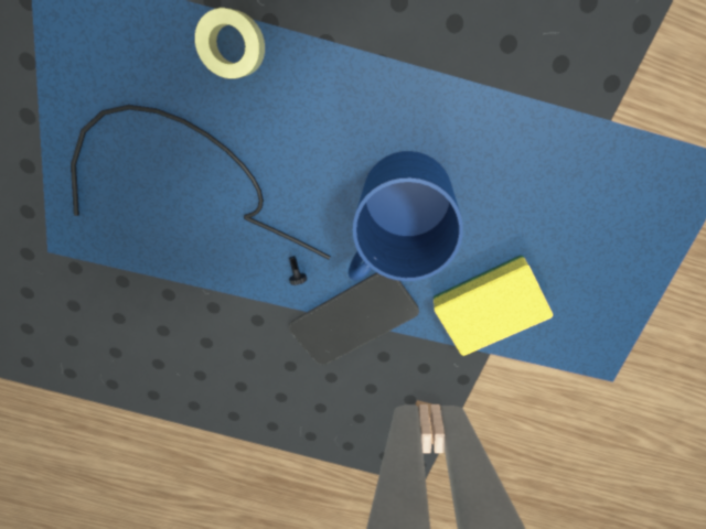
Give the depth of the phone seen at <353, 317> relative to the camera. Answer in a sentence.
The camera is separated from the phone seen at <353, 317> by 54.1 centimetres.

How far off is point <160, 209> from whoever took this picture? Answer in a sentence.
Seen from the camera, point <160, 209> lies at a depth of 51.7 centimetres.

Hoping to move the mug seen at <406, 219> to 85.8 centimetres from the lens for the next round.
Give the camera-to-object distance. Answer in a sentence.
The z-distance from the camera to the mug seen at <406, 219> is 48.8 centimetres.

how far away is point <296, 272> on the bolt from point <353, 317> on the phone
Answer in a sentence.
Measured point to point, point <353, 317> on the phone and point <296, 272> on the bolt are 8.3 centimetres apart.

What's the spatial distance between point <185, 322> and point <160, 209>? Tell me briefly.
Between point <185, 322> and point <160, 209>, the distance is 13.8 centimetres.

